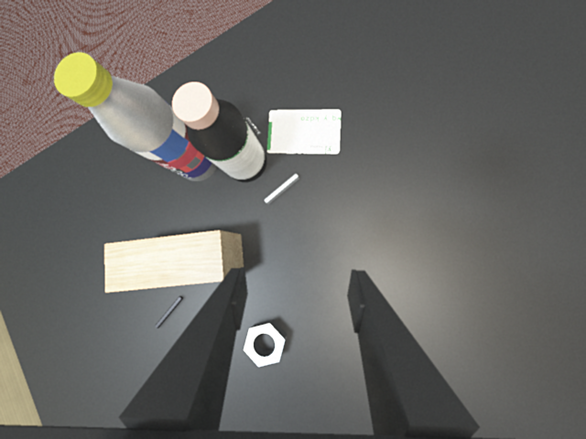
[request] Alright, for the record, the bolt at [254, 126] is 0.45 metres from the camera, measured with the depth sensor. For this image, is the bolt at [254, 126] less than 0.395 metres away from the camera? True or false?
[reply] false
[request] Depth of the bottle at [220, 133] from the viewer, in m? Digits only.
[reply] 0.297
